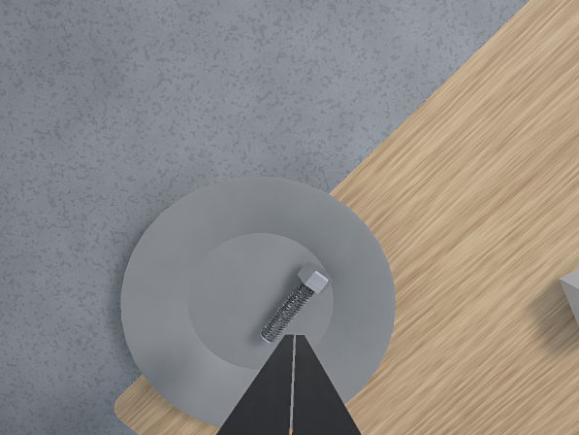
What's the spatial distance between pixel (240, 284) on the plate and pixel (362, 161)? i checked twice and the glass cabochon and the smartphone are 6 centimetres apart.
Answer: 9.5 centimetres
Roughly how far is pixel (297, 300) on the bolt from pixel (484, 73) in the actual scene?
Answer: That's roughly 15.5 centimetres.
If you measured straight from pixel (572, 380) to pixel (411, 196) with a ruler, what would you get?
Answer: I'd say 15.8 centimetres.
